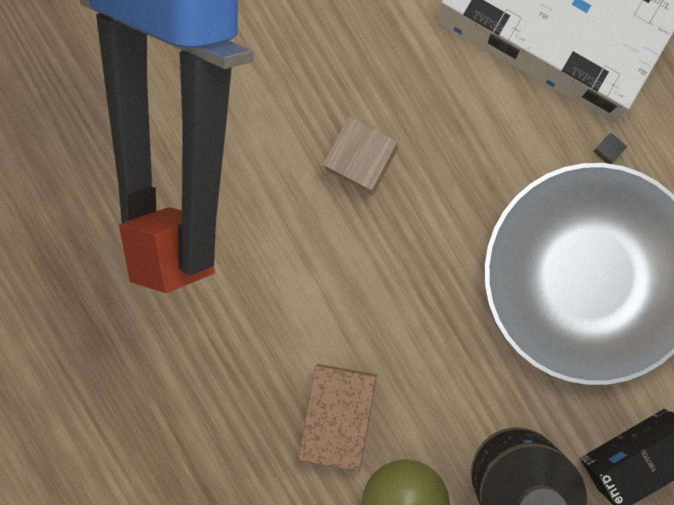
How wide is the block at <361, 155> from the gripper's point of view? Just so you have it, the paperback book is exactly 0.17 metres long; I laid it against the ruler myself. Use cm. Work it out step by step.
Depth ≈ 77.3 cm
Edges: (334, 142), (386, 169)
Size in the image = √((386 − 334)² + (169 − 142)²) = 59 px
Focal length ≈ 1080 px
Actual size = depth × size in the image ÷ focal length = 77.3 × 59 ÷ 1080 = 4.2 cm
